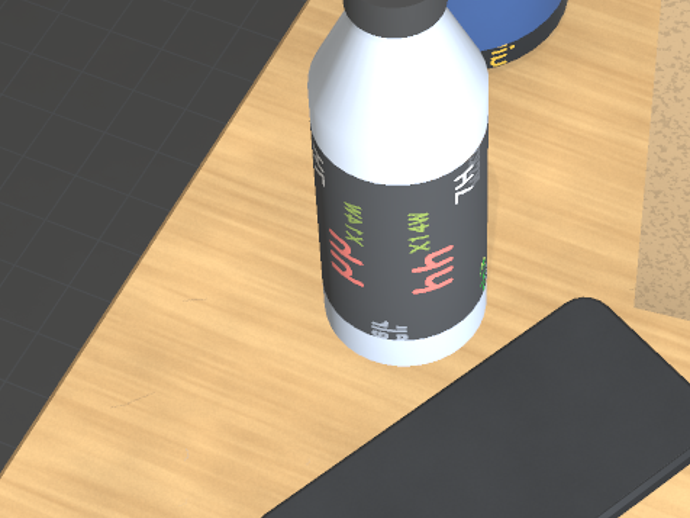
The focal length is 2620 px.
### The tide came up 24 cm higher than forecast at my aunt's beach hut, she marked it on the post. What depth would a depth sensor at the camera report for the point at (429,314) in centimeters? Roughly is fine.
Around 83 cm.

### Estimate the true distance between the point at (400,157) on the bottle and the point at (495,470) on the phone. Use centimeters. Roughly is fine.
Around 11 cm.

